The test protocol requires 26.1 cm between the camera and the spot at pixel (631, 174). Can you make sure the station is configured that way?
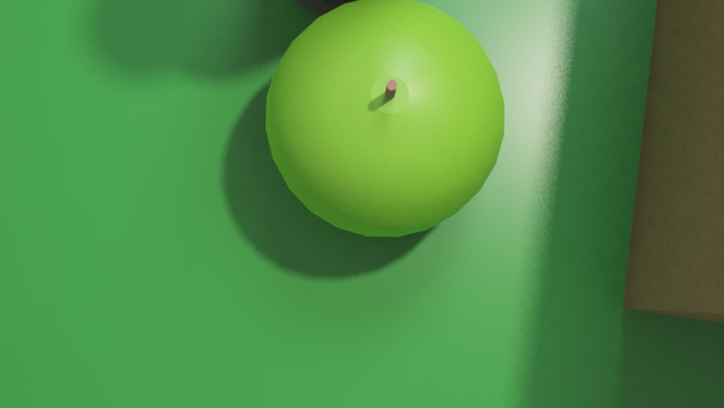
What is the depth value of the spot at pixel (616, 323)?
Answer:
28 cm
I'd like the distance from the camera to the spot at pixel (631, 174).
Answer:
28.5 cm
